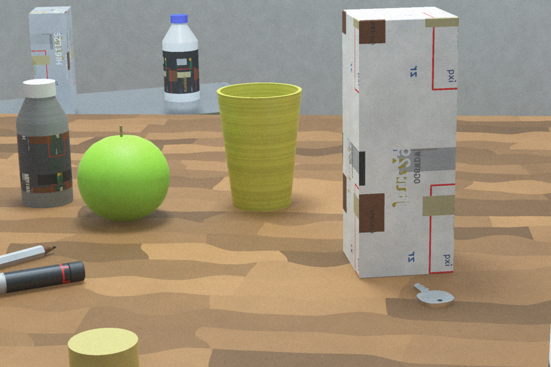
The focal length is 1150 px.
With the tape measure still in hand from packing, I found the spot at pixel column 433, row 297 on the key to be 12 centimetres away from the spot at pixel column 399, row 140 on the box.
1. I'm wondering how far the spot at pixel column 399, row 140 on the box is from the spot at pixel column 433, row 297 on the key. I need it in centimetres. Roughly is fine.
12 centimetres
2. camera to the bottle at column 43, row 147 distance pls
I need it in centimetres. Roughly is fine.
108 centimetres
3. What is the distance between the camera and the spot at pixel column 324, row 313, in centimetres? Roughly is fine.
82 centimetres
